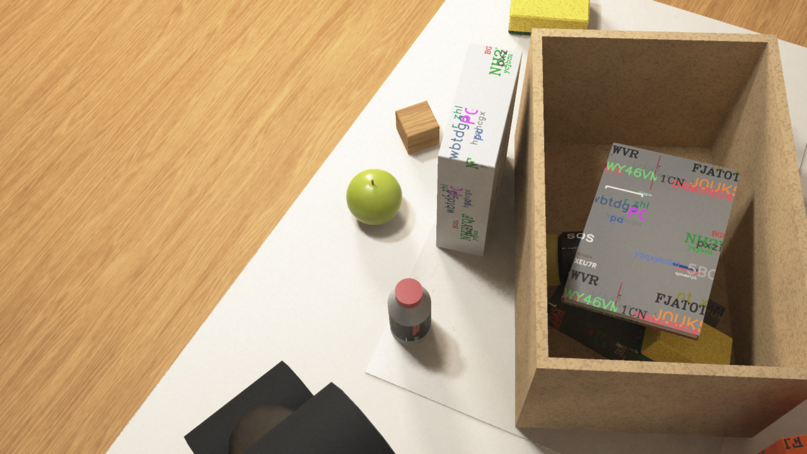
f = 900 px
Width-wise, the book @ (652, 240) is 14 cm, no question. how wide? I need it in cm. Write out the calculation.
Physical span = 14.0 cm, as given
So the width is 14.0 cm.
